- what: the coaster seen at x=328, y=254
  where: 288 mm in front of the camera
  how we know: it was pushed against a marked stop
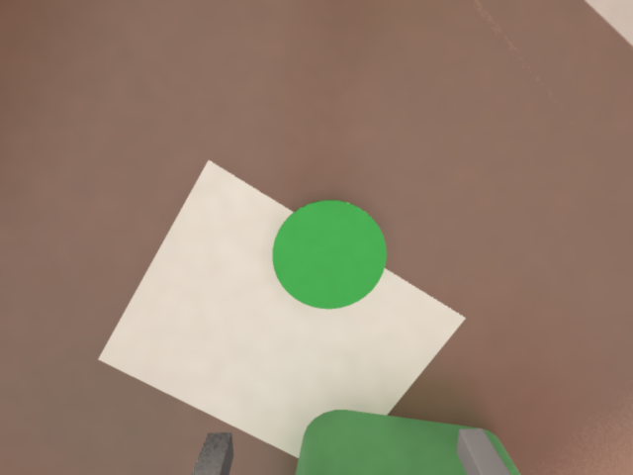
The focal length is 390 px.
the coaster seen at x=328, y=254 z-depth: 288 mm.
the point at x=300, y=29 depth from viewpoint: 251 mm.
